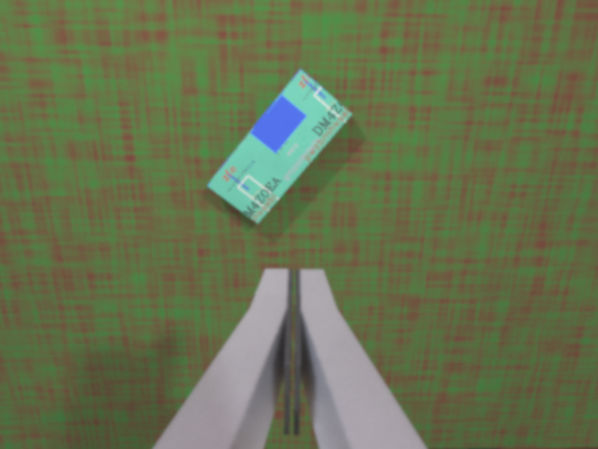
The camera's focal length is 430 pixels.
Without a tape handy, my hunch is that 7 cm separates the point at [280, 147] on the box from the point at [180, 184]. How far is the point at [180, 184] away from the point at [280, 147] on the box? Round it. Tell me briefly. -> About 9 cm apart.
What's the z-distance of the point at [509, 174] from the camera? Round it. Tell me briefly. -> Maybe 35 cm.
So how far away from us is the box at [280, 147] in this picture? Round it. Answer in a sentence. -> I'd estimate 31 cm.
